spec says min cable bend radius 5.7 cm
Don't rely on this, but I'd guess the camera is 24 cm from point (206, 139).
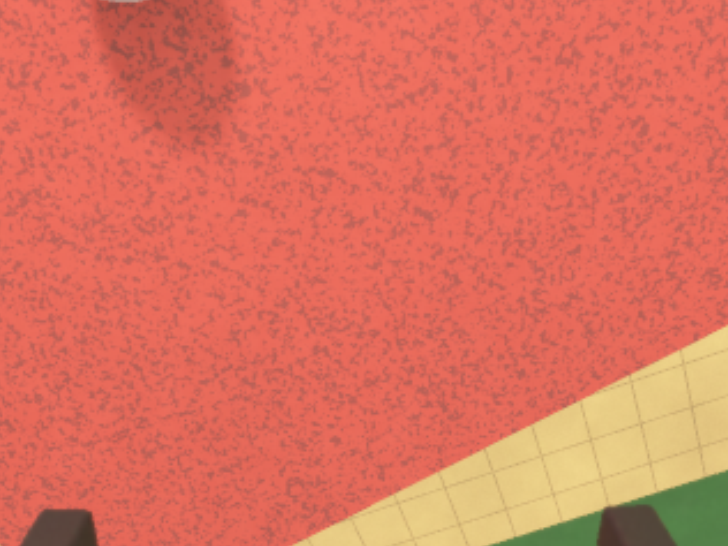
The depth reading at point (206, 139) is 22.7 cm.
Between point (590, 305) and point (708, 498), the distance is 98 cm.
